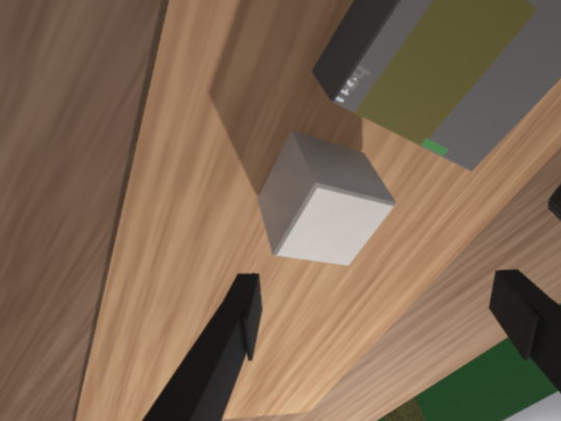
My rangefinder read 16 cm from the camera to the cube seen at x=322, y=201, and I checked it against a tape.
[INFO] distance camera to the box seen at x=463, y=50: 14.3 cm
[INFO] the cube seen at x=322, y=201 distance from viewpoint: 16 cm
